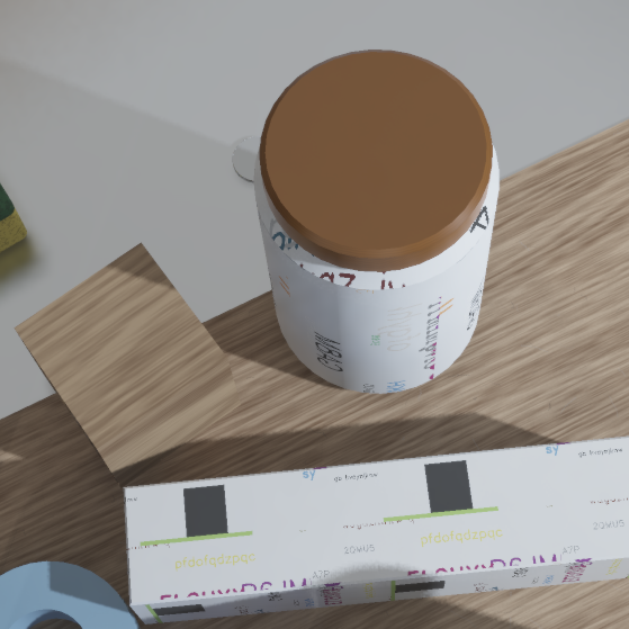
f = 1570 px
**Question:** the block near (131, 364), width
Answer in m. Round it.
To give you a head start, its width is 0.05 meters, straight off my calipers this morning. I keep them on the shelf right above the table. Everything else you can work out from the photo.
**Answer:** 0.05 meters

